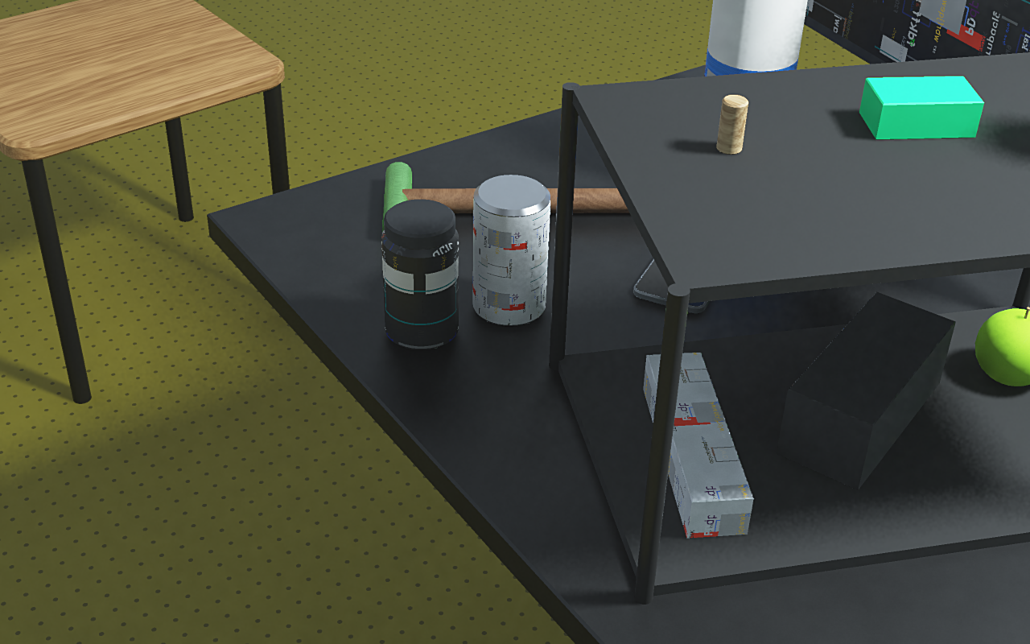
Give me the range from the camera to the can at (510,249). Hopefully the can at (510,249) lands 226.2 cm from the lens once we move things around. 116.6 cm
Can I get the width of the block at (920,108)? 4.5 cm
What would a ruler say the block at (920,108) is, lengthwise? 8.3 cm
